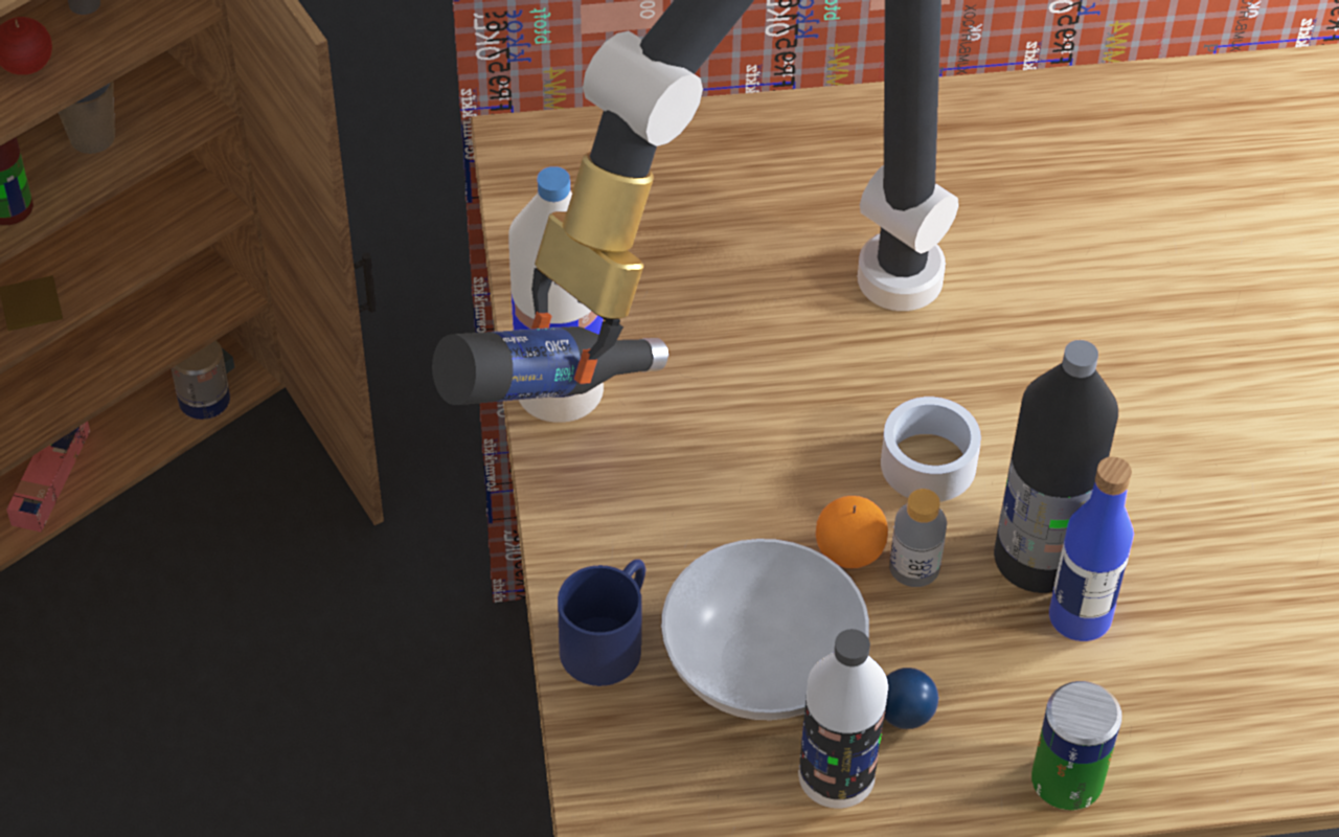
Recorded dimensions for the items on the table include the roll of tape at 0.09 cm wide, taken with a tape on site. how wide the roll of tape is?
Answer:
Roughly 0.09 m. The 0.09 cm figure must have the wrong number or unit.
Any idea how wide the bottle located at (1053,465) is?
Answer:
0.08 m
